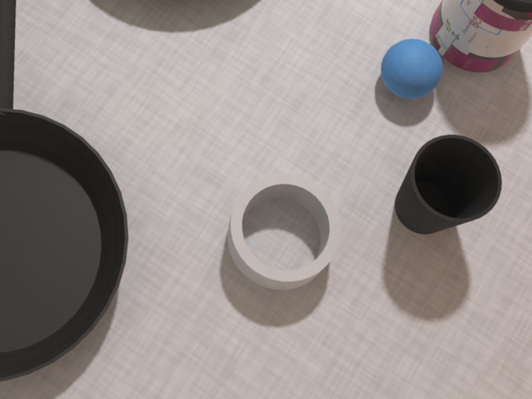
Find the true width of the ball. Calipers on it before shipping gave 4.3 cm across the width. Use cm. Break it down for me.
Real span = 4.3 cm (as stated)
No estimate is needed, so the answer is 4.3 cm.
